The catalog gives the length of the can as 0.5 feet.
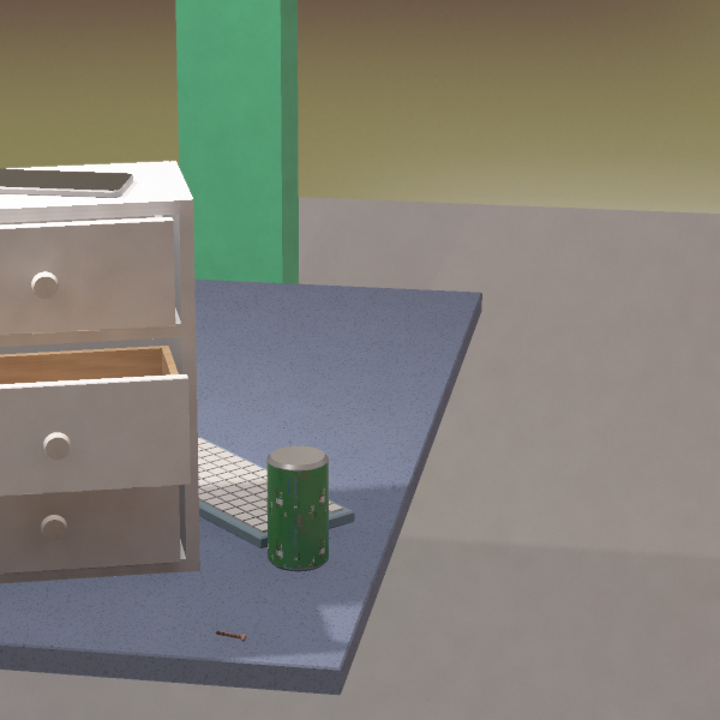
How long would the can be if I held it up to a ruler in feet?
0.5 feet
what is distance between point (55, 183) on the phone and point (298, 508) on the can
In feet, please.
about 1.6 feet
